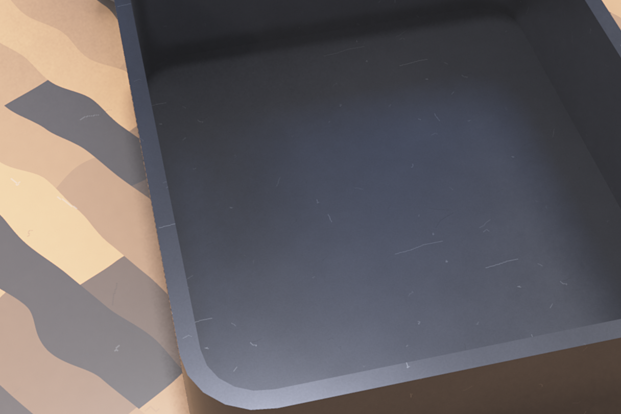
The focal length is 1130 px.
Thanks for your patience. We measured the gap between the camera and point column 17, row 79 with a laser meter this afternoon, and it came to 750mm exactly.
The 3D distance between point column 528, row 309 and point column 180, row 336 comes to 208mm.
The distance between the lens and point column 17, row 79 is 750mm.
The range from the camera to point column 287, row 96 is 730mm.
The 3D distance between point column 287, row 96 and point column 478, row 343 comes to 219mm.
